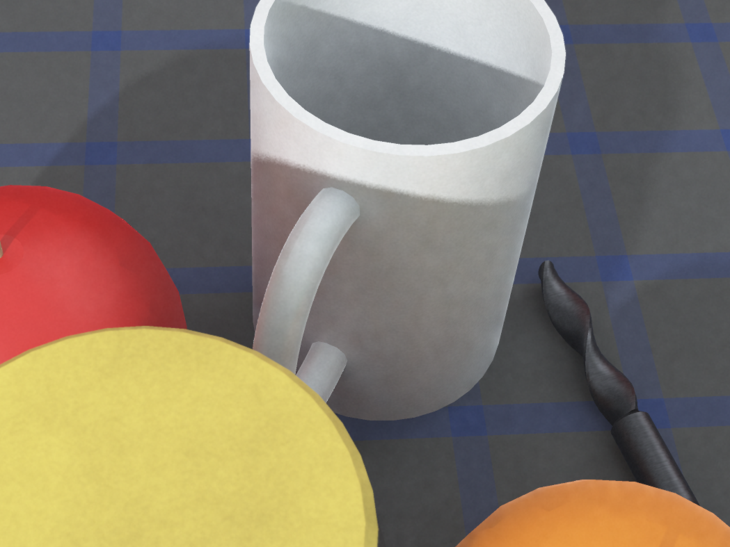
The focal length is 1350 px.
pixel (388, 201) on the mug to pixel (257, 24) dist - 2 in
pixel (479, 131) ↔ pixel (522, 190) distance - 2 in
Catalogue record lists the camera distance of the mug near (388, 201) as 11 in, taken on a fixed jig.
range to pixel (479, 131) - 13 in
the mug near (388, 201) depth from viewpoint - 11 in
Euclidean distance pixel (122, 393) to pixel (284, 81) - 5 in
